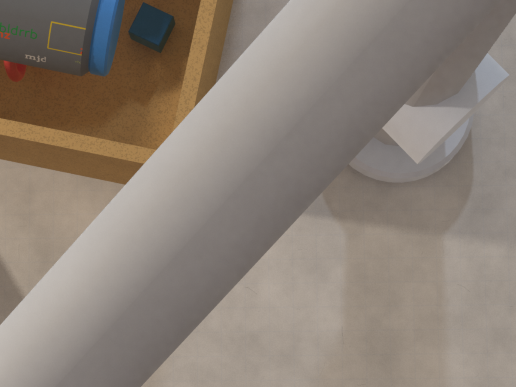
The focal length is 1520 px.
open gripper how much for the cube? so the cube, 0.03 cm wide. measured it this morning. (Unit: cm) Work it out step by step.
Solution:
0.03 cm can't be right, so I'll go by the picture.
Depth ≈ 135.0 cm
Endpoints: (134, 18), (169, 36)
Size in the image = √((169 − 134)² + (36 − 18)²) = 39 px
Real size = depth × size in the image / focal length = 135.0 × 39 / 1520 = 3.5 cm
